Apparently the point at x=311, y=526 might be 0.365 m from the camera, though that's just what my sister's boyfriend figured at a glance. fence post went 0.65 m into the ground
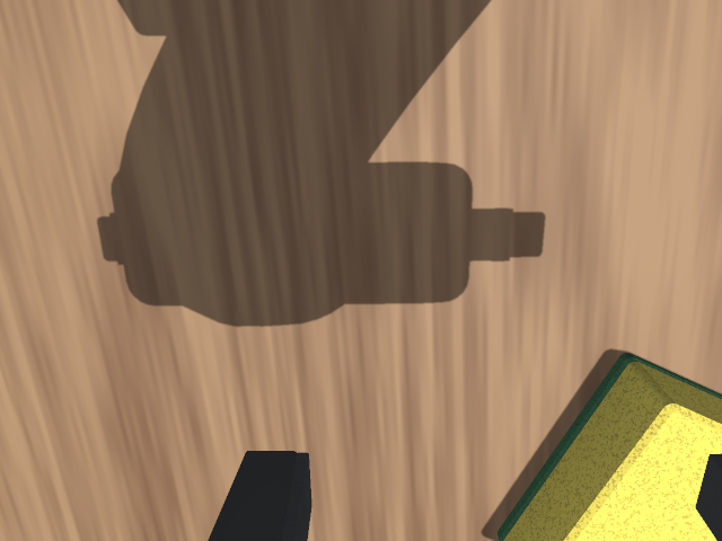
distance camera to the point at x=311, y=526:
0.254 m
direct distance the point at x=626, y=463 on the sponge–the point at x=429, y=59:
0.149 m
